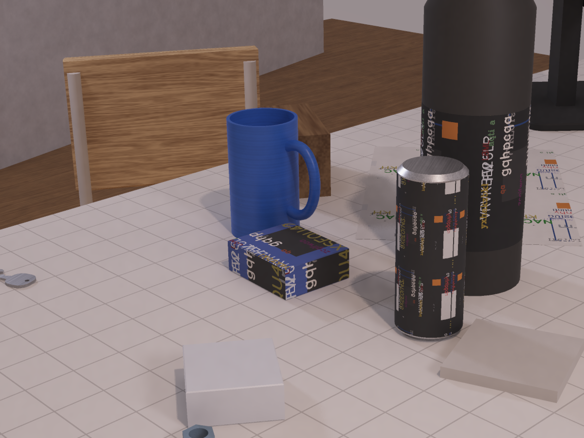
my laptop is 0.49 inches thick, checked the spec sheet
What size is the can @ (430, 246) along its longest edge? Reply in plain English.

Along its longest axis, the can @ (430, 246) measures 5.5 inches.

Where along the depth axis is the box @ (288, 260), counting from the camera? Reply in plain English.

The camera is separated from the box @ (288, 260) by 34.7 inches.

